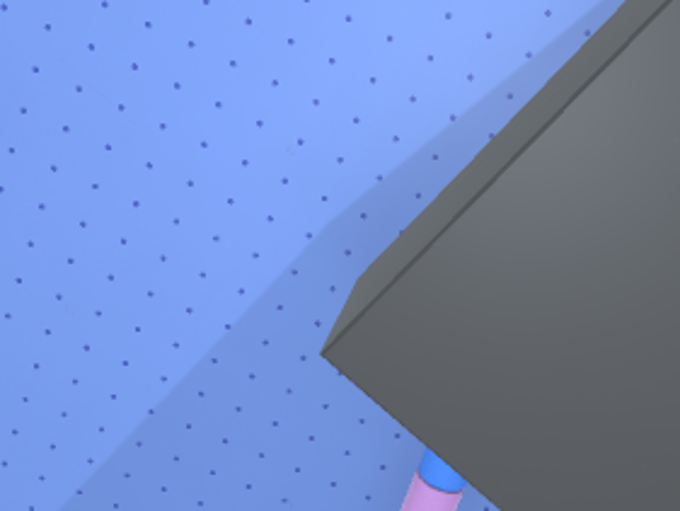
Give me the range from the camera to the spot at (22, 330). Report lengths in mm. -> 249
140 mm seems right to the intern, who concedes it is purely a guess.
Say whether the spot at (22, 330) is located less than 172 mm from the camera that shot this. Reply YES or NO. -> NO
